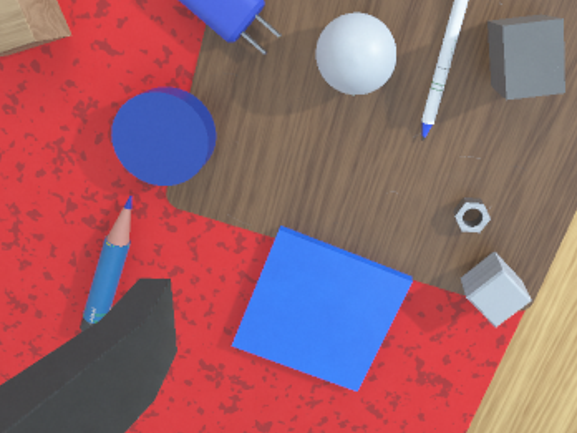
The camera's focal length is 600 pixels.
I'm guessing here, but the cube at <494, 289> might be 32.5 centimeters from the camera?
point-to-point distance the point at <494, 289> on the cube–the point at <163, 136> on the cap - 21.8 centimeters
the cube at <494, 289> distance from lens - 35.7 centimeters
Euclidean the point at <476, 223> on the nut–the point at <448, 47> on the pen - 11.1 centimeters
